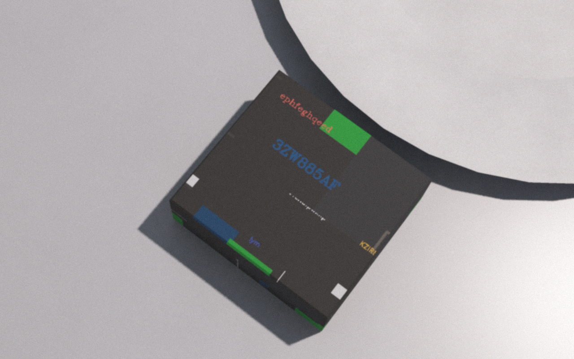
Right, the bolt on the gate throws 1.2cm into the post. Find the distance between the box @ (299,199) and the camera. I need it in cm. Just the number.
39.2

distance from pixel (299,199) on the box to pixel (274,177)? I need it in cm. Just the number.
1.3

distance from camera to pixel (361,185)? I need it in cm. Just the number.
39.5

